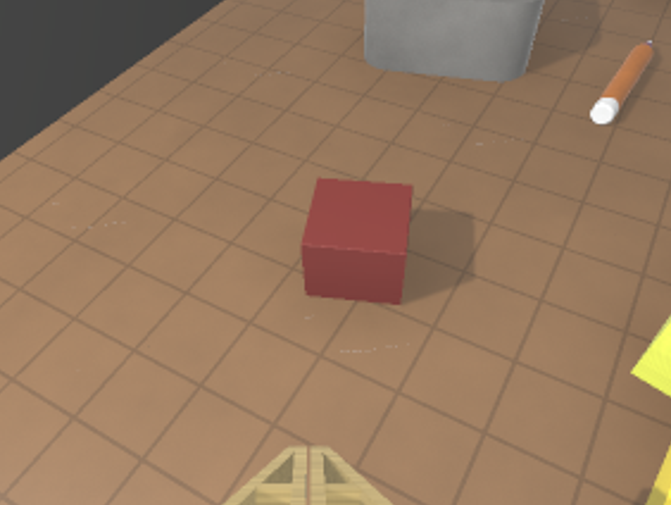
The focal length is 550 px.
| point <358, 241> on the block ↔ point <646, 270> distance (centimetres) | 15 |
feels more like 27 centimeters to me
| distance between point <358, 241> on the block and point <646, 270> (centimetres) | 15 |
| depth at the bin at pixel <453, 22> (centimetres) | 38 |
